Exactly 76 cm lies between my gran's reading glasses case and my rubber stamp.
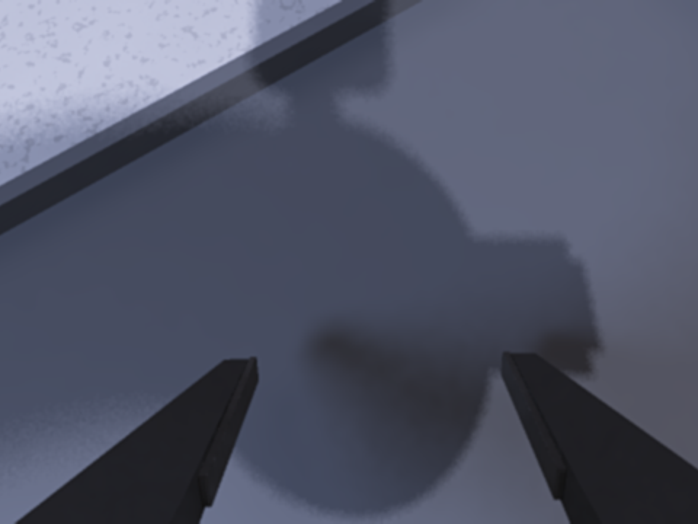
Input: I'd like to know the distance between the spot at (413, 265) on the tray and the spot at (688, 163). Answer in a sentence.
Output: That's roughly 7.5 cm.
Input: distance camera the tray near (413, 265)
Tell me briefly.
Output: 13.3 cm or so.
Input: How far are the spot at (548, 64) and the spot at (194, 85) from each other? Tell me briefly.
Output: Approximately 10 cm.
